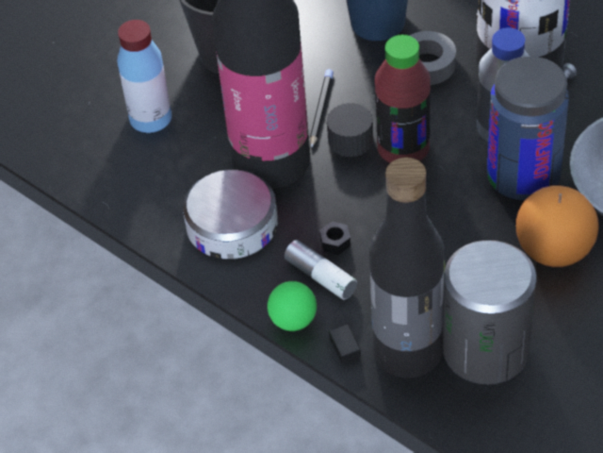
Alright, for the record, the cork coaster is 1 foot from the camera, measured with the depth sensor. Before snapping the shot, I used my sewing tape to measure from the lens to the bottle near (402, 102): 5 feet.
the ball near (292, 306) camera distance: 5 feet
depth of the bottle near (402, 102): 5 feet
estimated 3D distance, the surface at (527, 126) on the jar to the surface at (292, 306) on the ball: 1 foot
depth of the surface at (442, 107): 5 feet
